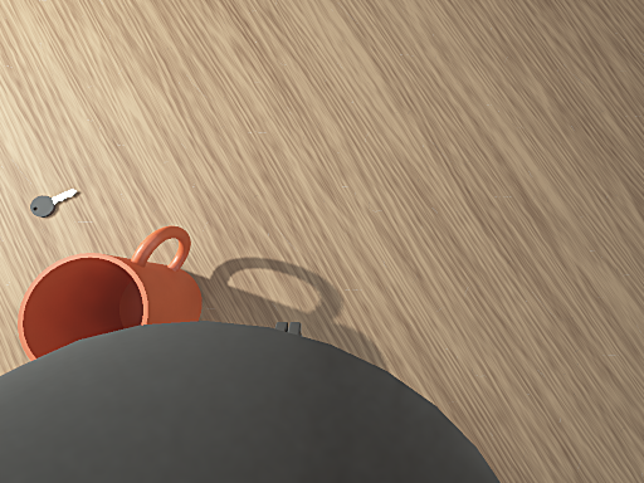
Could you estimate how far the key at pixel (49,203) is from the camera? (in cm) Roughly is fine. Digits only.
31
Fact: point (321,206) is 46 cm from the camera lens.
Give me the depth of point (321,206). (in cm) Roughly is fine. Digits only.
46
